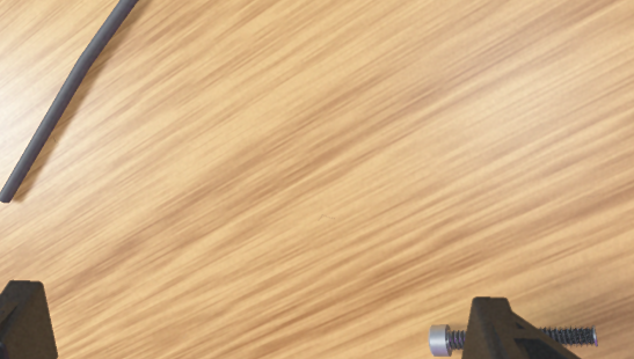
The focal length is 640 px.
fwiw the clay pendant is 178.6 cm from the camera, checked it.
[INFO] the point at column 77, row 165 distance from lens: 20.7 cm.
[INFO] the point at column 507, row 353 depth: 11.1 cm.
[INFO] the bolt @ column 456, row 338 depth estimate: 15.9 cm.
